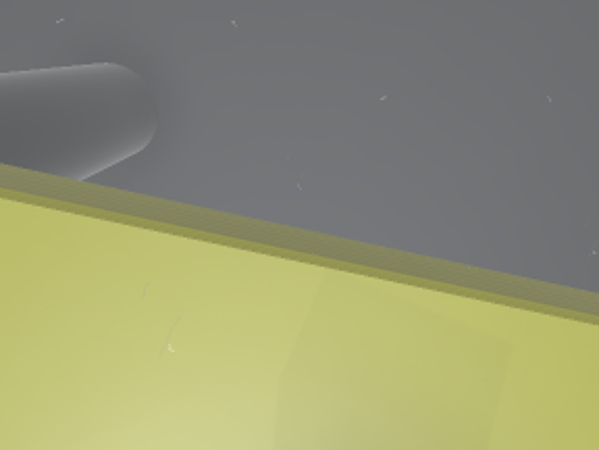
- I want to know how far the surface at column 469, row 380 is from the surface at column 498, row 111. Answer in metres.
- 0.63 m
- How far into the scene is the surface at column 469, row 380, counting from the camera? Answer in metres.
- 0.208 m
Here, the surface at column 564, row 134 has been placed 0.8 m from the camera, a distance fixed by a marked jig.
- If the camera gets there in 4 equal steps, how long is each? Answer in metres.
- 0.2 m
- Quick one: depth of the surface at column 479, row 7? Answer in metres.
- 0.783 m
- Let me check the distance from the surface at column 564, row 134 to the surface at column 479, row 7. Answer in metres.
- 0.147 m
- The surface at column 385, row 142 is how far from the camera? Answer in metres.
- 0.818 m
